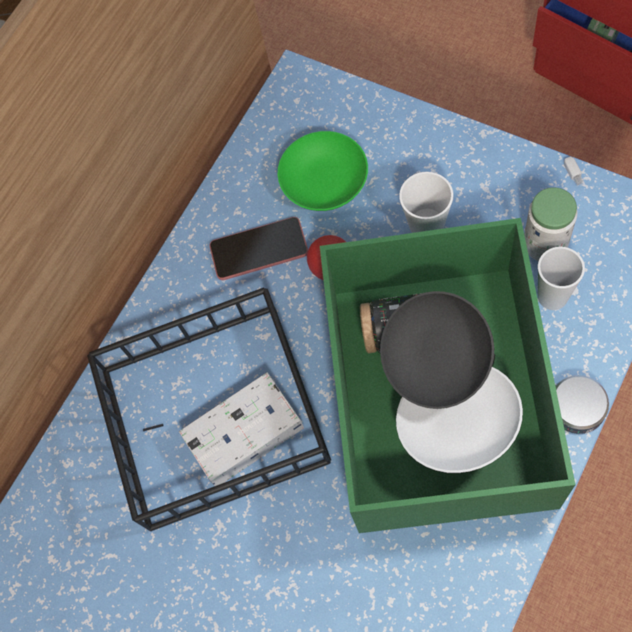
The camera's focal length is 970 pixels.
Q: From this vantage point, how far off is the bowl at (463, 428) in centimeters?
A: 142
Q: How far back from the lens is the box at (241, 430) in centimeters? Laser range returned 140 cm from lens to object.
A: 140
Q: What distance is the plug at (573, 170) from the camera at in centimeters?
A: 153
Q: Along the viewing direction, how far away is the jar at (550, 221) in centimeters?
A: 138
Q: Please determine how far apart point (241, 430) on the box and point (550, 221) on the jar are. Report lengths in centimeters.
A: 54
